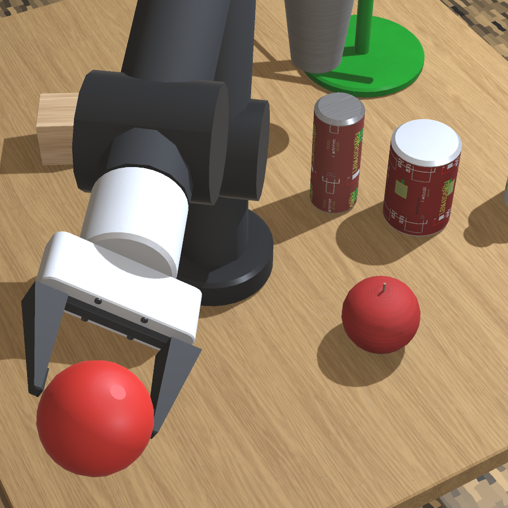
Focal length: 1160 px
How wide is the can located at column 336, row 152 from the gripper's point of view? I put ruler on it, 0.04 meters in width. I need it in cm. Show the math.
Real size = 4.0 cm (given)
There's nothing to calculate: the width is 4.0 cm.
